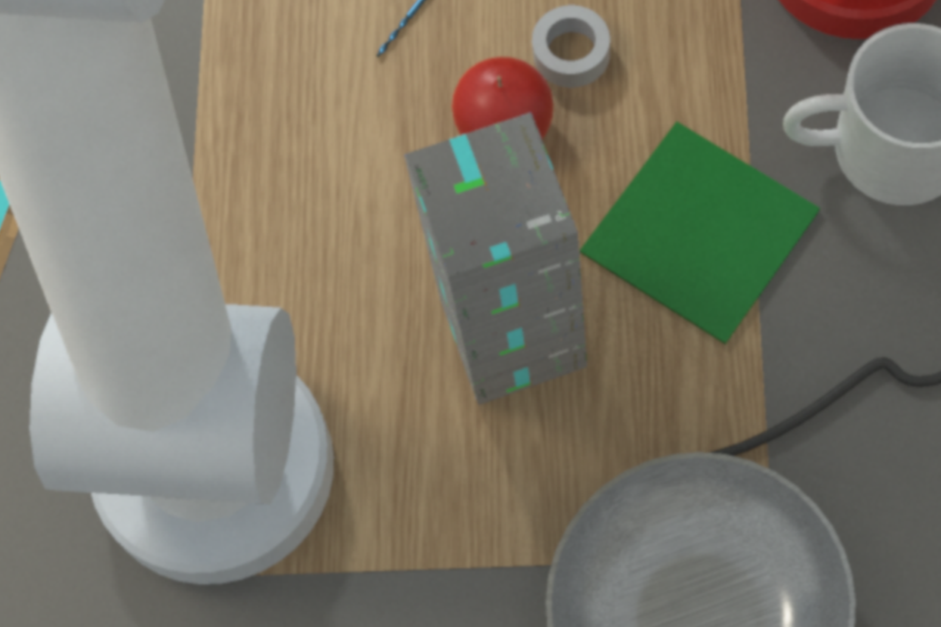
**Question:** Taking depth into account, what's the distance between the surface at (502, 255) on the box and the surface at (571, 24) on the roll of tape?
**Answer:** Approx. 31.6 cm

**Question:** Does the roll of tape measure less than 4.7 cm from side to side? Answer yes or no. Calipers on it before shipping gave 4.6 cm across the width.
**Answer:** Yes

